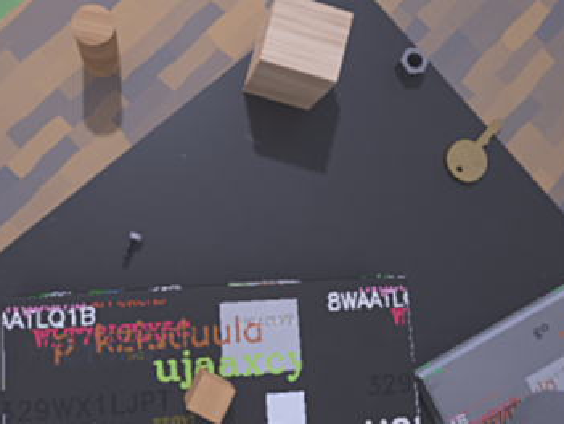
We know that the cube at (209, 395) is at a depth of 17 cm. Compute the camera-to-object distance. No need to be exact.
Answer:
17 cm
